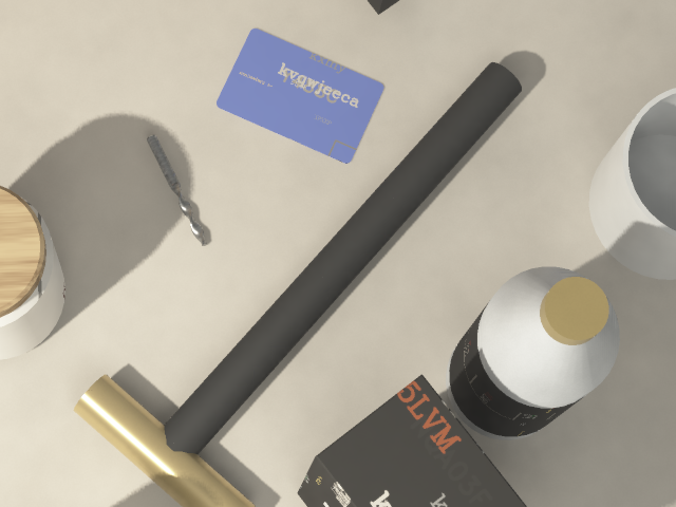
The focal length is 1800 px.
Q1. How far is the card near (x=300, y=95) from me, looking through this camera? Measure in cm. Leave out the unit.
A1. 105.6

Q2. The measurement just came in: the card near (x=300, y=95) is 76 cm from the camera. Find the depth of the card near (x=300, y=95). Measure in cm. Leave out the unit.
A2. 76

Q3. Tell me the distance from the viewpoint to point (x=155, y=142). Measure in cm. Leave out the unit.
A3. 74.7

